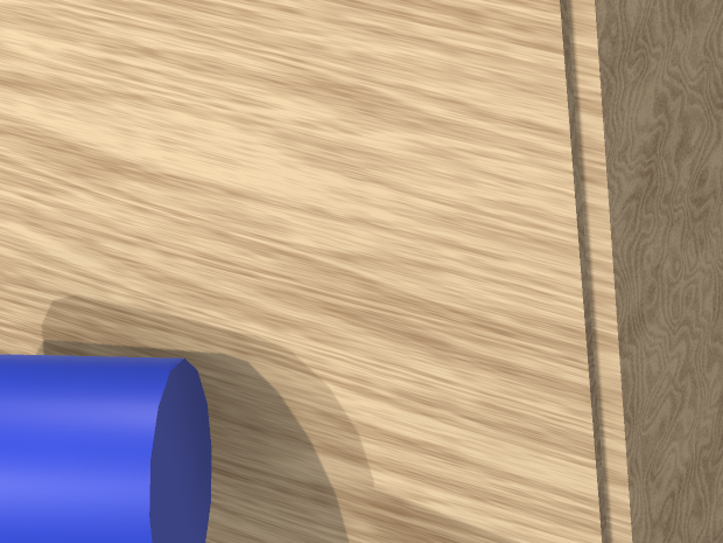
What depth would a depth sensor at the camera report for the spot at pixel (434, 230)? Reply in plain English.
Roughly 80.9cm from the viewpoint.
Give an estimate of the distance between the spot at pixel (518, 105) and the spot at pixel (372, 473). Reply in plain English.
Somewhere around 16.2cm.
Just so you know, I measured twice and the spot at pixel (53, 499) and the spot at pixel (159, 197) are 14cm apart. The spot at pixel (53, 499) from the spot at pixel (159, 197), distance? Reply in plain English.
It comes to 14cm.
